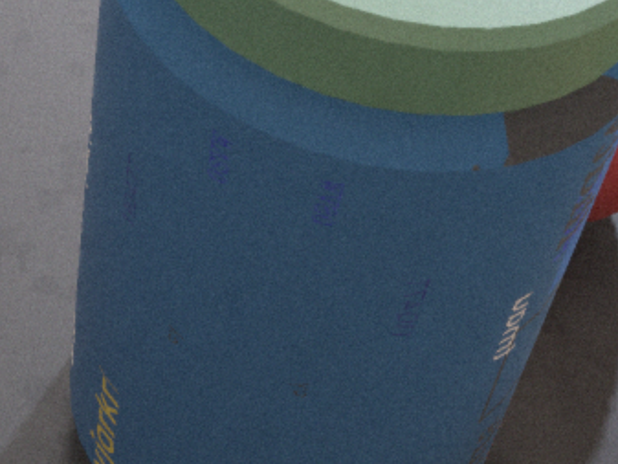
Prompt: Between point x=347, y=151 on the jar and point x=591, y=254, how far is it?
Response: 15.7cm

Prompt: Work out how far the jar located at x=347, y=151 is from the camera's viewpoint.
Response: 21cm

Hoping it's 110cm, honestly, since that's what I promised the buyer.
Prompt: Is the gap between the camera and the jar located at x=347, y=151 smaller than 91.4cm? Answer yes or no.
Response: yes

